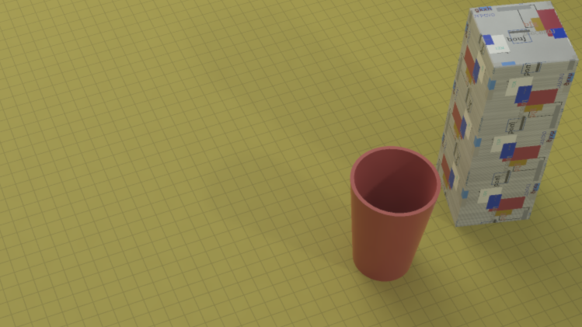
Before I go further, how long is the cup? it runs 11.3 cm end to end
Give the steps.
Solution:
Actual size ~ 11.3 cm (as stated)
There's nothing to calculate: the length is 11.3 cm.
